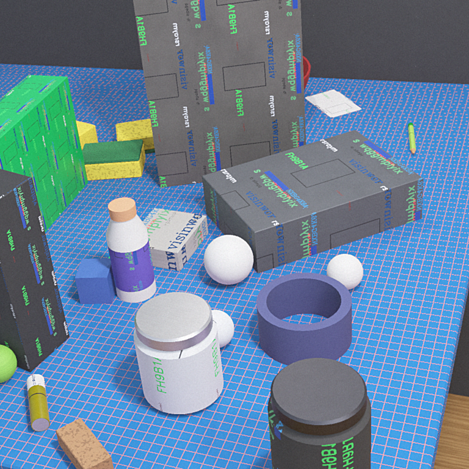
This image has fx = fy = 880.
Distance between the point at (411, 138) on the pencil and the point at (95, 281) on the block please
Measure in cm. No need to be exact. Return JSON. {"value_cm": 52}
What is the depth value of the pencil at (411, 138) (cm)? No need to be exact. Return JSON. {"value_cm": 123}
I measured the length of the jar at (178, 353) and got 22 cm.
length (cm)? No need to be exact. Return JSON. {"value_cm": 22}
